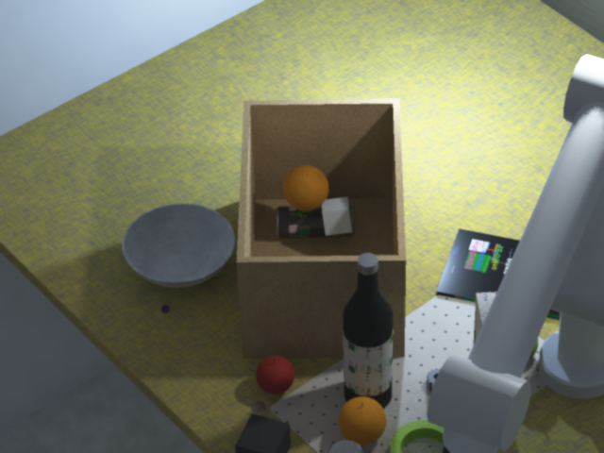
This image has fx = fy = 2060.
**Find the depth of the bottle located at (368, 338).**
10.2 feet

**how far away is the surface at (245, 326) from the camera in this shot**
10.7 feet

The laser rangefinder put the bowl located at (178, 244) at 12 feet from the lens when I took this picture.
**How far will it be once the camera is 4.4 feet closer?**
7.6 feet

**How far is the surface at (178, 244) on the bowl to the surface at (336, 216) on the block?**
1 foot

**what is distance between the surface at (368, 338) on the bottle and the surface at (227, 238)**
1.5 feet

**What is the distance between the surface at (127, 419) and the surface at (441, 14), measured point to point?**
3.6 feet

